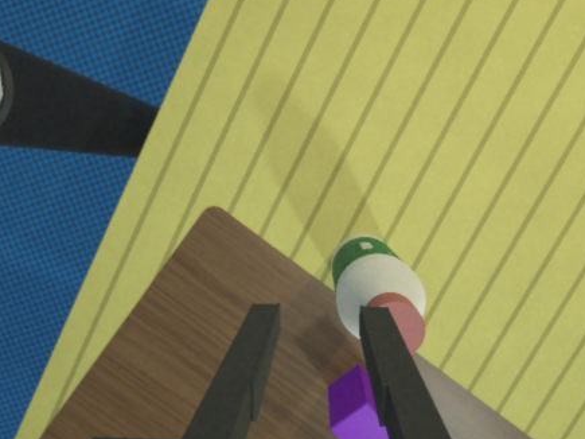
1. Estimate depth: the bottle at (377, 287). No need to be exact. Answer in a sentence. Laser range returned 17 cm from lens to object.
The answer is 17 cm.
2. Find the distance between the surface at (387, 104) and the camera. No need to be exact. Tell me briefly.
25 cm.
